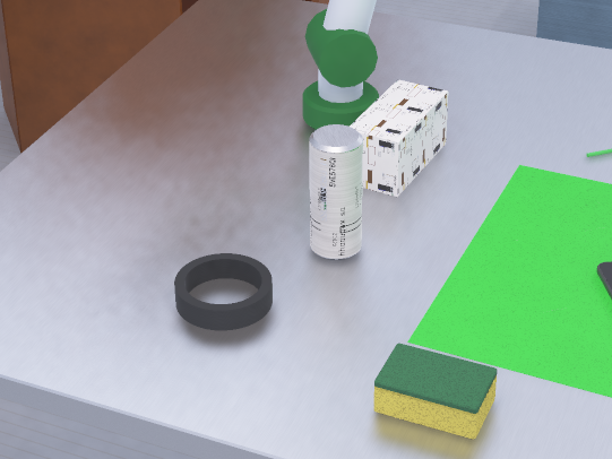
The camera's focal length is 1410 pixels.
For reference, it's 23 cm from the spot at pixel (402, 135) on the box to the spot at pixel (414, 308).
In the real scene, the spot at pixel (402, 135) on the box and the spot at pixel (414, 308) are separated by 23 cm, point to point.
